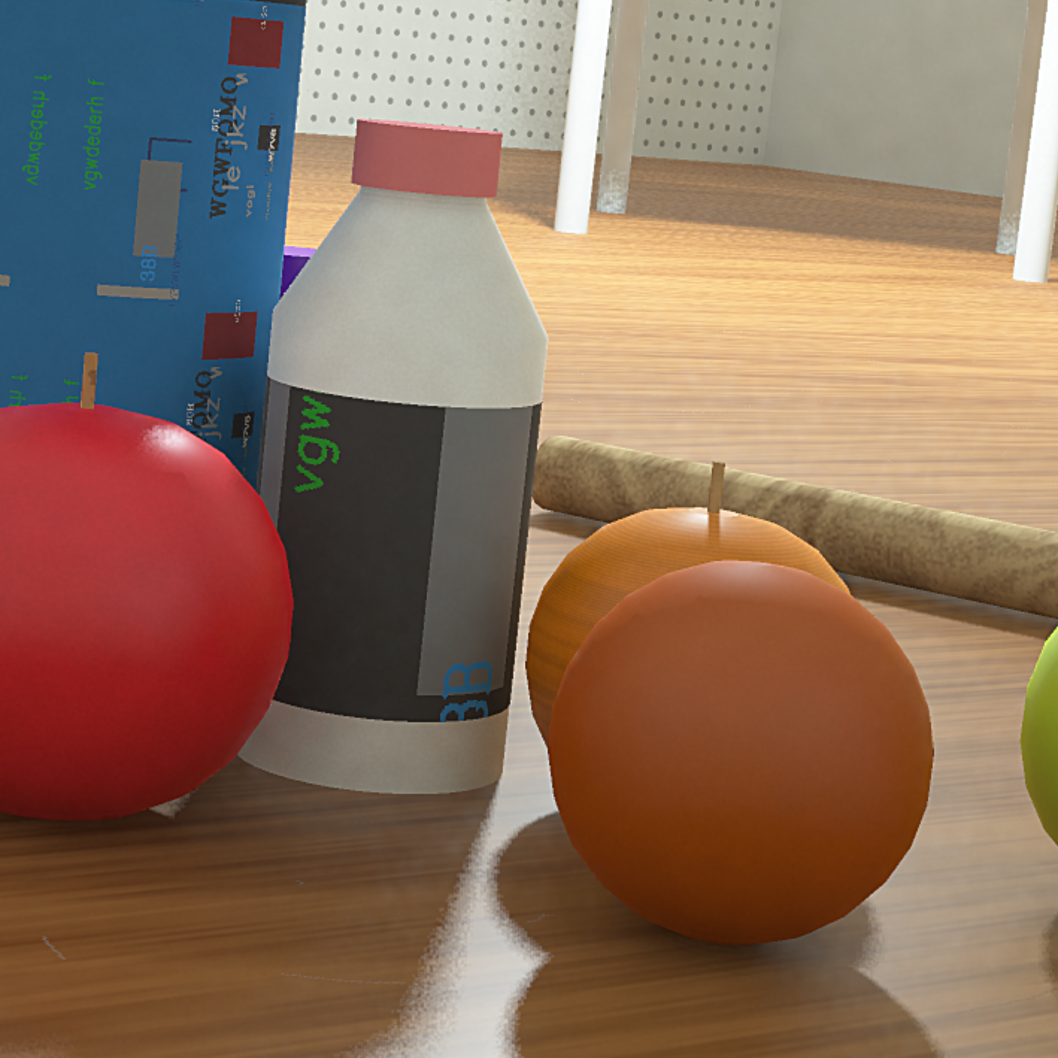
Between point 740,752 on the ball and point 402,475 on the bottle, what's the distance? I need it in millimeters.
126 mm
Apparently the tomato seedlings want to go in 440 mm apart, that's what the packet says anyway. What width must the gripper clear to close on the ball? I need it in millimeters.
65 mm
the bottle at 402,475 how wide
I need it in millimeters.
56 mm
